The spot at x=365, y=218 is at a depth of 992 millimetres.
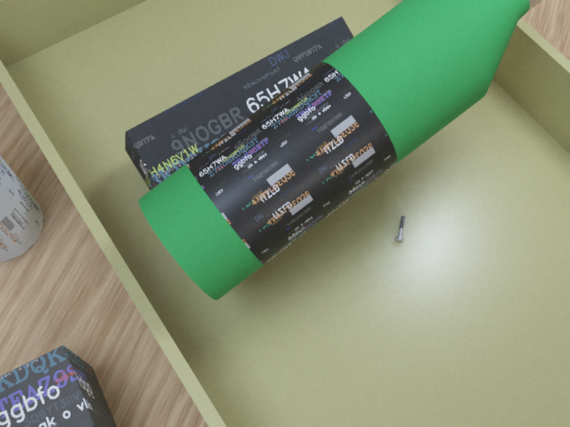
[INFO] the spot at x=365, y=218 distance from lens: 992 millimetres
